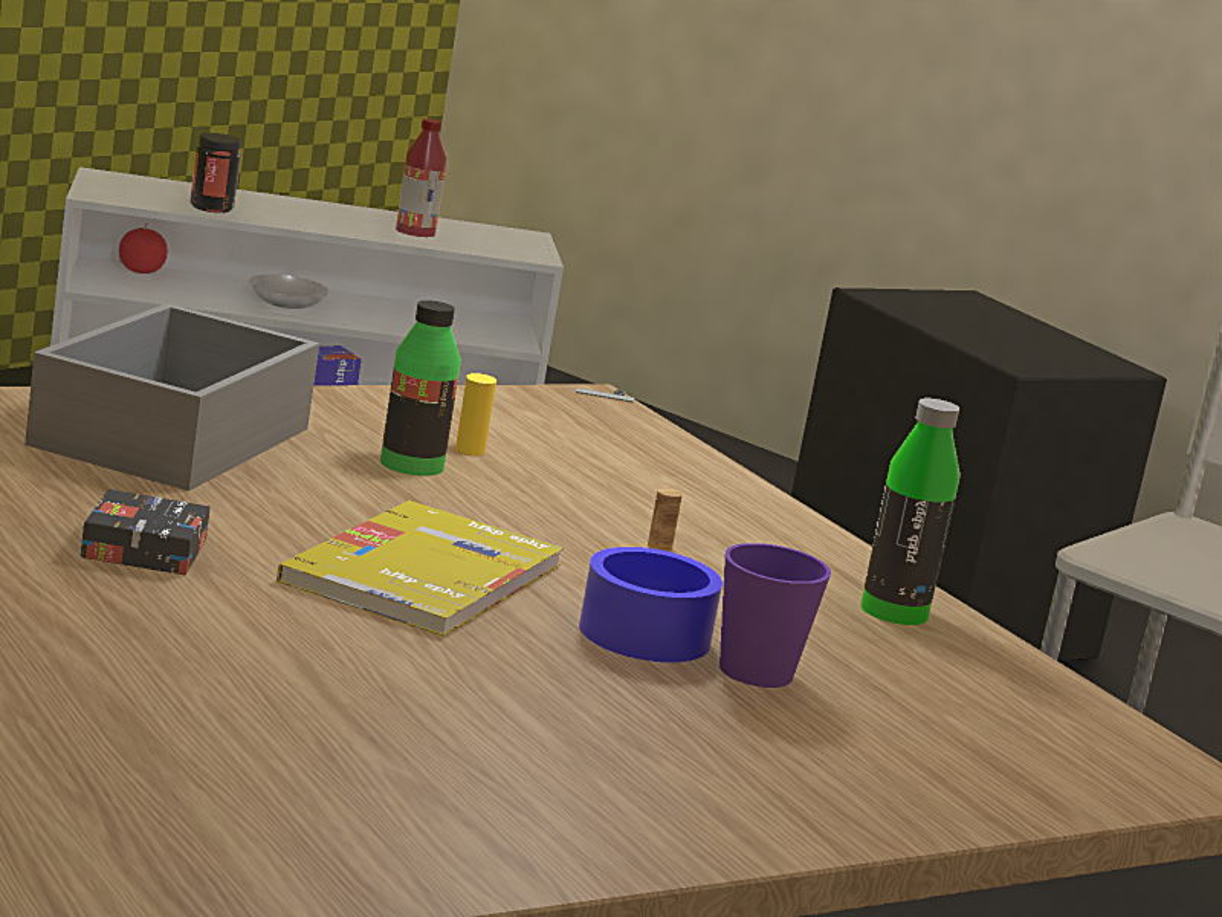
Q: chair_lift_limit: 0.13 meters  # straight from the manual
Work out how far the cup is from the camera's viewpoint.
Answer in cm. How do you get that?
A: Actual size ≈ 10.2 cm
Endpoints: (753, 685), (781, 546)
Apparent size = √((781 - 753)² + (685 - 546)²) = 142 px
Focal length ≈ 2490 px
Depth = focal length · actual size / apparent size = 2490 · 10.2 / 142 = 178.9 cm
